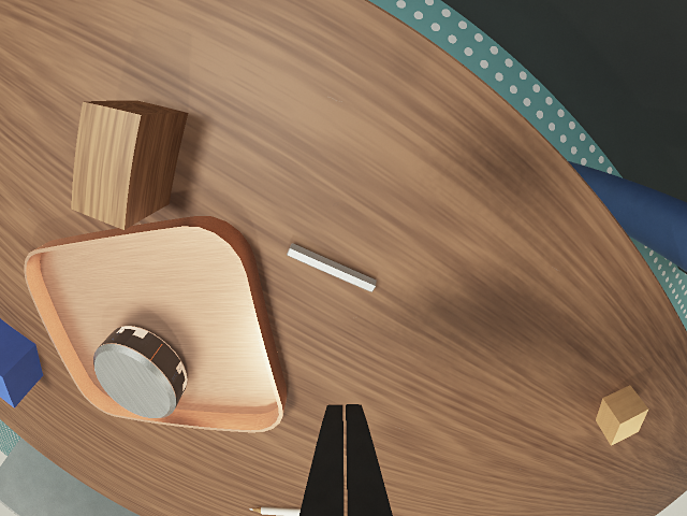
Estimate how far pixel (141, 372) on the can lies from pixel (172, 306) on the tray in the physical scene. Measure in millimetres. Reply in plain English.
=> Straight-line distance, pixel (172, 306) on the tray to pixel (141, 372) on the can: 60 millimeters.
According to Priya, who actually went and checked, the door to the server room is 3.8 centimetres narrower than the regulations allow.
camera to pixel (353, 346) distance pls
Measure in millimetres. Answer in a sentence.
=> Measured from the camera, pixel (353, 346) is 255 millimeters away.
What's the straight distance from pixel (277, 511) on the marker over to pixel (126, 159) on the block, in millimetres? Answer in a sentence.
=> Measured point to point, pixel (277, 511) on the marker and pixel (126, 159) on the block are 441 millimeters apart.
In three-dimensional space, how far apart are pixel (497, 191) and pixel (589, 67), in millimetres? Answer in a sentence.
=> A string stretched from pixel (497, 191) to pixel (589, 67) would measure 650 millimeters.
